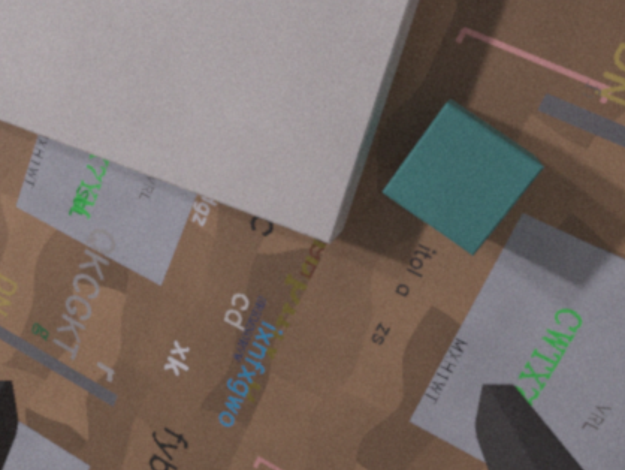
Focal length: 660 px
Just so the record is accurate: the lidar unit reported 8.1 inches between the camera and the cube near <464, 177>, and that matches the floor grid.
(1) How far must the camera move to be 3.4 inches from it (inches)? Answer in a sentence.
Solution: That would be 4.7 inches.
